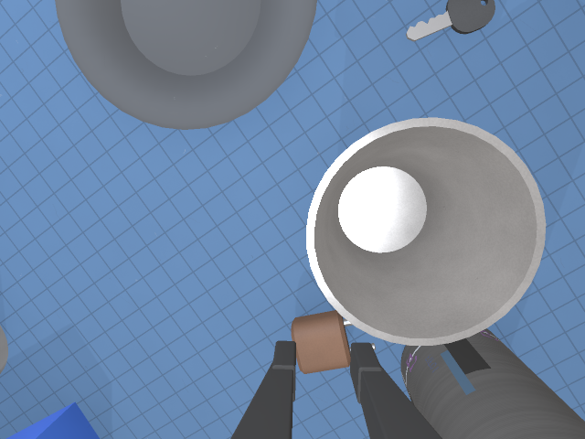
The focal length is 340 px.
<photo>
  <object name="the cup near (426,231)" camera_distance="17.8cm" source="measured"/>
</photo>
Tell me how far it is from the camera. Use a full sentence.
The cup near (426,231) has a depth from the camera of 17.8cm.
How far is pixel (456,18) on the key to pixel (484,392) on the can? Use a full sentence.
Pixel (456,18) on the key and pixel (484,392) on the can are 17.2cm apart.
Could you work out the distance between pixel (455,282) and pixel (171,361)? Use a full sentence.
The segment joining pixel (455,282) and pixel (171,361) has a length of 17.5cm.
